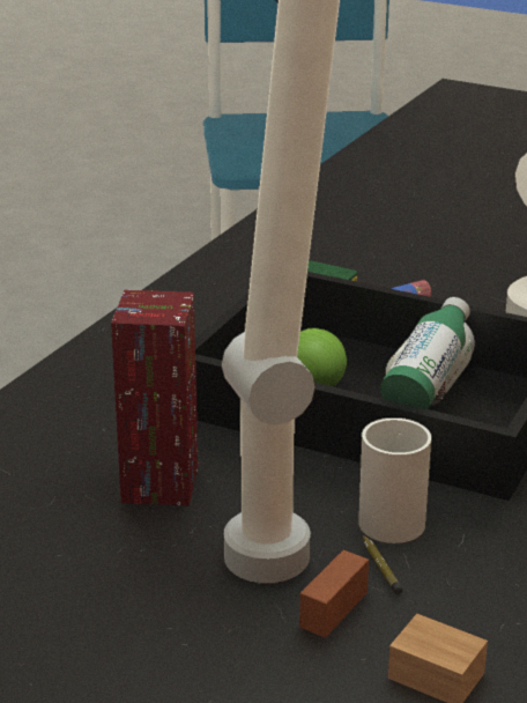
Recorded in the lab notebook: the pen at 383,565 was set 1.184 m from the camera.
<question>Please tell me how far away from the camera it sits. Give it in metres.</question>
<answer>1.184 m</answer>
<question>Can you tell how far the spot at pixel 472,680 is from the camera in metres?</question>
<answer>1.052 m</answer>
